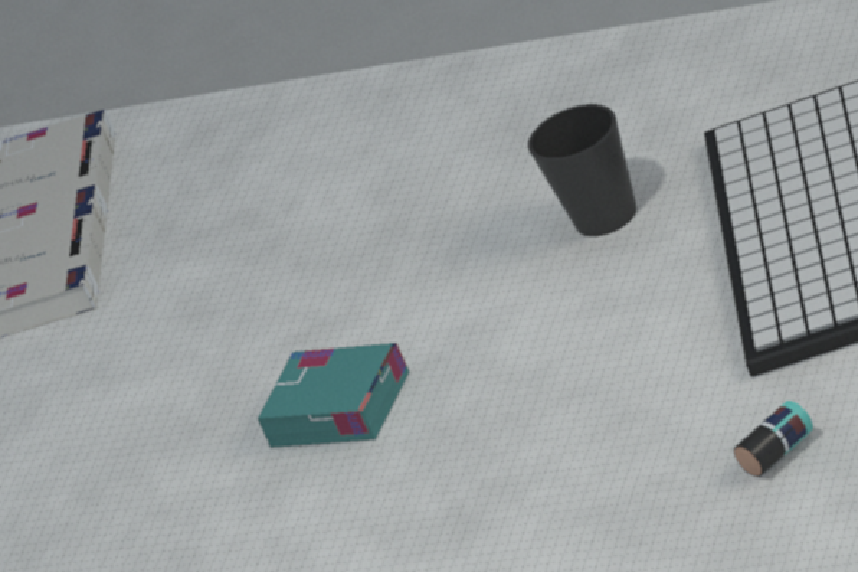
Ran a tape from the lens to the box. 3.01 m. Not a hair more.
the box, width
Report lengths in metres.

0.08 m.

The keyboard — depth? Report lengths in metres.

2.99 m.

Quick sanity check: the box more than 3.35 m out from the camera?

Nope.

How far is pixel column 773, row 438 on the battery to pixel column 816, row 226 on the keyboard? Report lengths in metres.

0.2 m.

